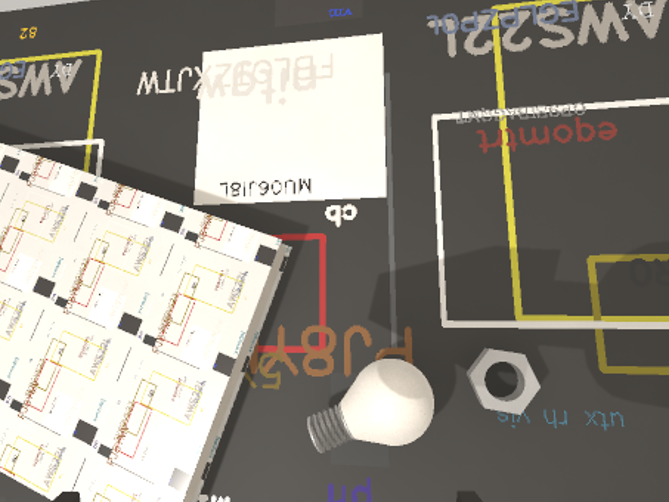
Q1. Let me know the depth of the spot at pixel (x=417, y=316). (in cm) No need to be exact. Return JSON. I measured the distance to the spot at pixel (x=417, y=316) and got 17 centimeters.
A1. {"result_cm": 17}

